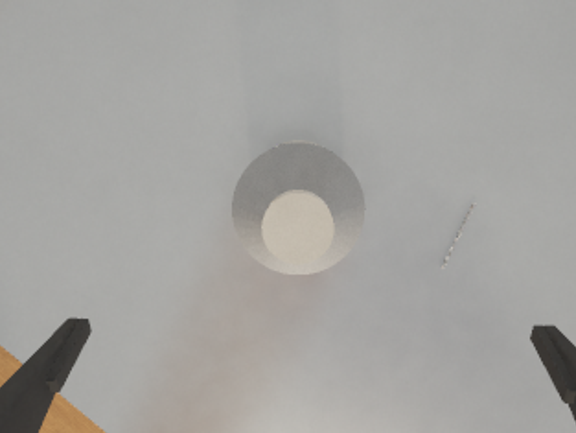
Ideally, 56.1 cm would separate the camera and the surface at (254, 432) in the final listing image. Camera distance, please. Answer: 43 cm
